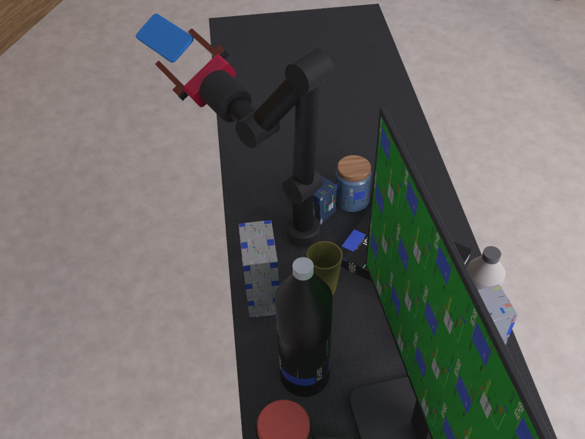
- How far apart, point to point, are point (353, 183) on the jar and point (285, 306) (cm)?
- Somewhere around 46.4cm.
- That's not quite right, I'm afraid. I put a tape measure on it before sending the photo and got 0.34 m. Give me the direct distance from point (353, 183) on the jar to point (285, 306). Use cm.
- That's given as 34cm.
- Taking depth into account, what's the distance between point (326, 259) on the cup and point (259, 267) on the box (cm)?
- It comes to 12.9cm.
